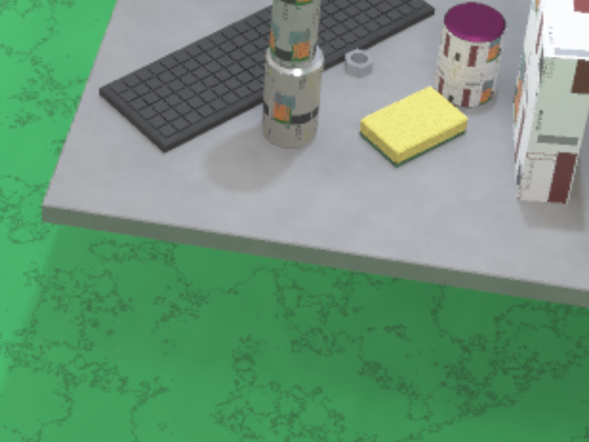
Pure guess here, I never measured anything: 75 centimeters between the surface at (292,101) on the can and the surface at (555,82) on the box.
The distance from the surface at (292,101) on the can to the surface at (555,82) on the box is 30 centimeters.
